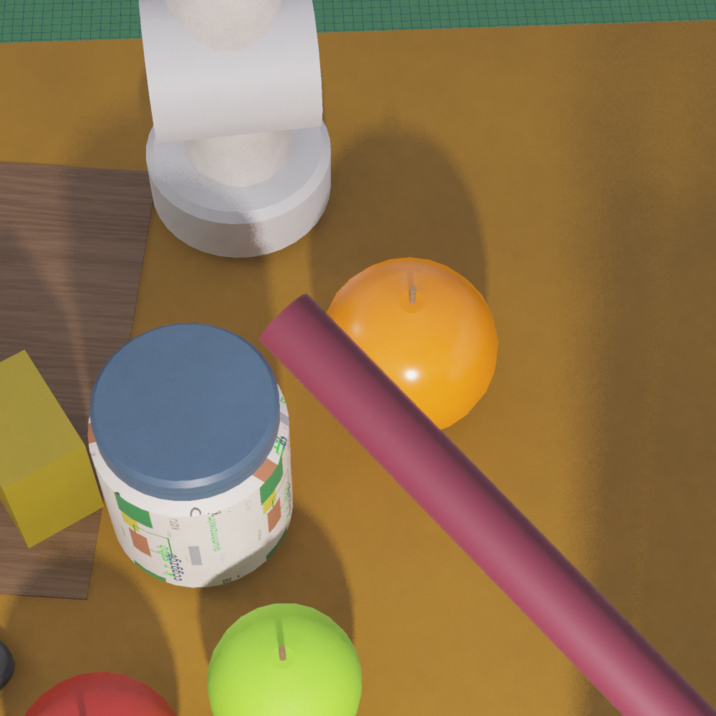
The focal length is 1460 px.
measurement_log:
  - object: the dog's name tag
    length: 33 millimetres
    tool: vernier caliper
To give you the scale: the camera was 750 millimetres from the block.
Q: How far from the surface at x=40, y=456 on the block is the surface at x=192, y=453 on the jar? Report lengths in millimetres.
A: About 99 millimetres
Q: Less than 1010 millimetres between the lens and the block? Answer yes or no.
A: Yes
